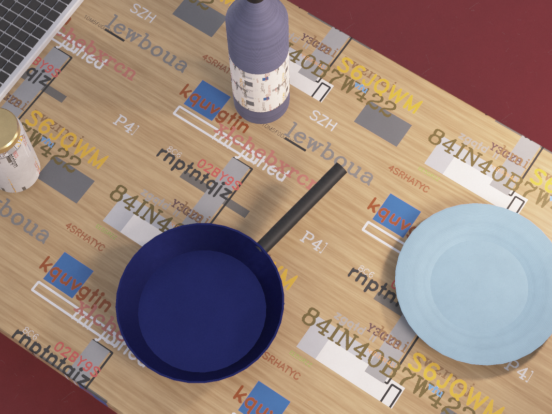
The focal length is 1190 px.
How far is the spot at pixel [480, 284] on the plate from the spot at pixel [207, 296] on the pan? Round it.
0.4m
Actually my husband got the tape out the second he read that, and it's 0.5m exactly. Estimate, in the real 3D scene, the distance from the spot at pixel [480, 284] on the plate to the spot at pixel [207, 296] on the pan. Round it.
0.5m
